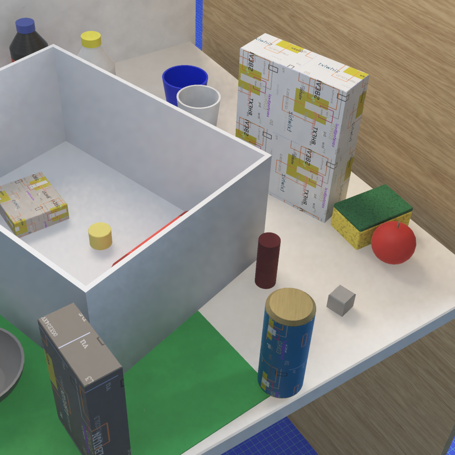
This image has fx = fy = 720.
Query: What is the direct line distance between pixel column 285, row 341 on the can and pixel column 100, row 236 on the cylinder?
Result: Looks like 33.4cm.
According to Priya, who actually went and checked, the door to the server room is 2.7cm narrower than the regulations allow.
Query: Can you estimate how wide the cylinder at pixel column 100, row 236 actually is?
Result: It measures about 3cm.
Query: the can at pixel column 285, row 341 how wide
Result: About 5.2cm across.
